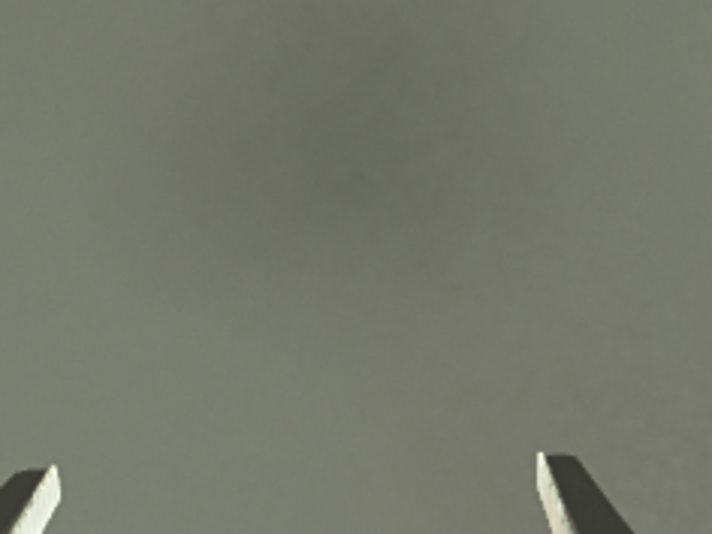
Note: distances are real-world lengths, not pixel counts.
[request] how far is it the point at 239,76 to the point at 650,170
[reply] 0.068 m or so.
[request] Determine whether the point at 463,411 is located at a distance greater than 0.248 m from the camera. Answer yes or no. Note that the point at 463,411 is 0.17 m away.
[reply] No.
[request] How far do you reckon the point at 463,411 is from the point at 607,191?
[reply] 0.048 m
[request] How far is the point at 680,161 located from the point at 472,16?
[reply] Straight line: 0.043 m.
